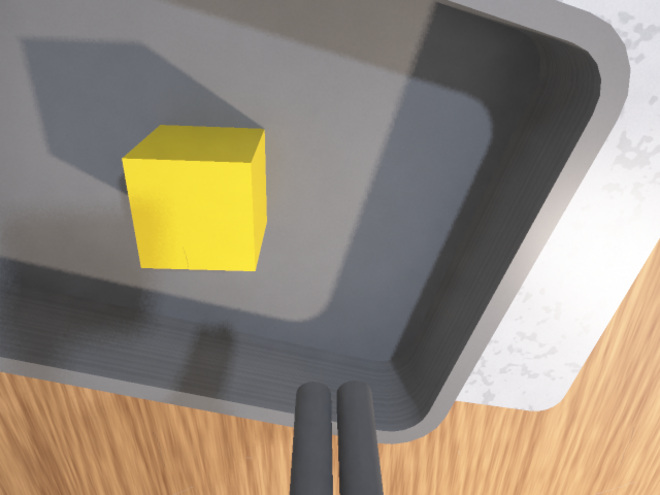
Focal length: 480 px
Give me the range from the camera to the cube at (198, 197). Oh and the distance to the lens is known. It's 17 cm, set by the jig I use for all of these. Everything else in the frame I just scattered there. 17 cm
